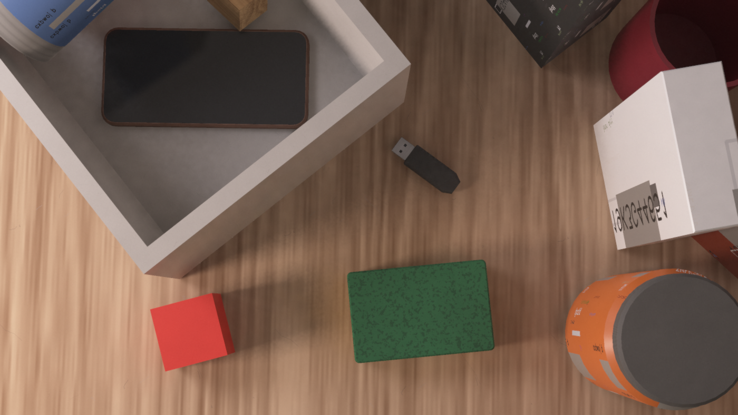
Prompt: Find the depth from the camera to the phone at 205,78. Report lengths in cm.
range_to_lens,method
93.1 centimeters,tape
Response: 93.1 centimeters

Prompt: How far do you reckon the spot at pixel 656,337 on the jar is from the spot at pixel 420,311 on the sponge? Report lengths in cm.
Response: approximately 21 centimeters

